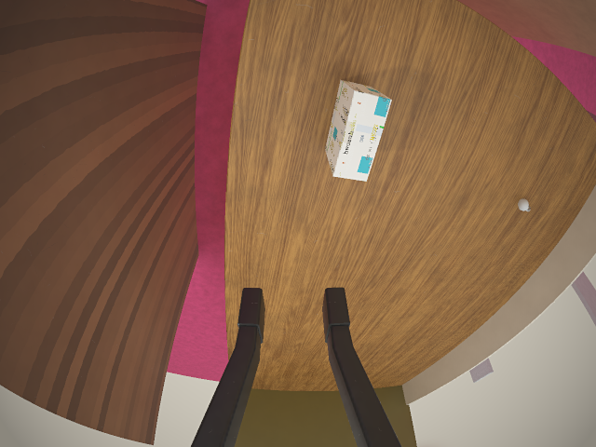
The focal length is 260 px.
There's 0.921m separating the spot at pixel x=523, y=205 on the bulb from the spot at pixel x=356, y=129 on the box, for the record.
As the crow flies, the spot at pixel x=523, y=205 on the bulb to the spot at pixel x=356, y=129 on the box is 0.921m.
